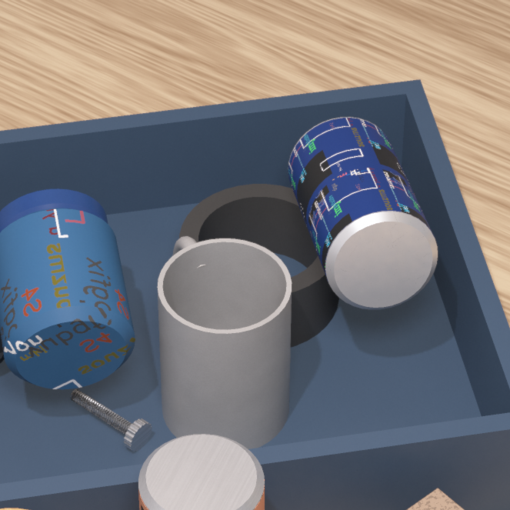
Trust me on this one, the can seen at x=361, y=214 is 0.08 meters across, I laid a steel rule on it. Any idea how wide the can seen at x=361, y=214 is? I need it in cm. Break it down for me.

True span ≈ 8.0 cm (given)
There's nothing to calculate: the width is 8.0 cm.
